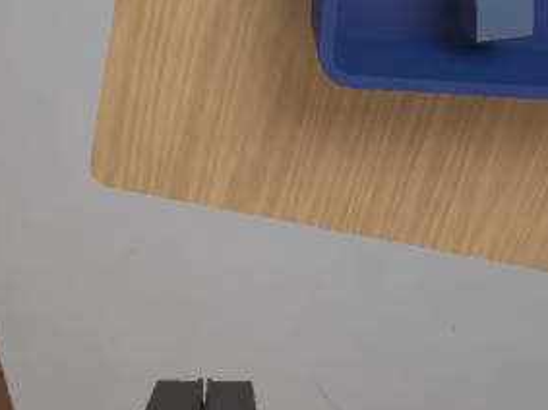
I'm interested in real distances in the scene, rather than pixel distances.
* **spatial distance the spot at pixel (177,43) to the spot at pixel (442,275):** 232 millimeters
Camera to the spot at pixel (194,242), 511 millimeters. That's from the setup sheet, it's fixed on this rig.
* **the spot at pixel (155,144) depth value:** 476 millimeters
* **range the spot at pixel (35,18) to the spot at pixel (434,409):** 384 millimeters
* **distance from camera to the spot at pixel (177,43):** 445 millimeters
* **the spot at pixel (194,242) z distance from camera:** 511 millimeters
